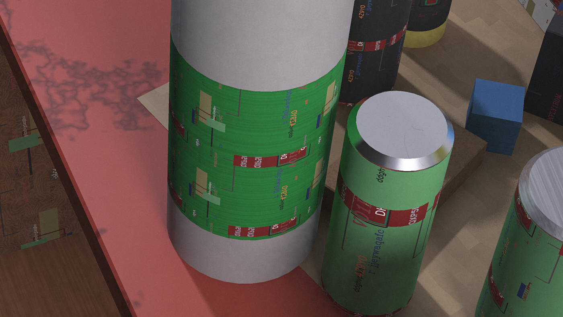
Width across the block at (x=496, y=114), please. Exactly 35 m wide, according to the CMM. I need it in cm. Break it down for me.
35 m can't be right, so I'll go by the picture.
Distance ≈ 79.6 cm
Endpoints: (467, 112), (521, 122)
Size in pixels = √((521 - 467)² + (122 - 112)²) = 55 px
Focal length ≈ 1310 px
Real size = distance · size in pixels / focal length = 79.6 · 55 / 1310 = 3.3 cm
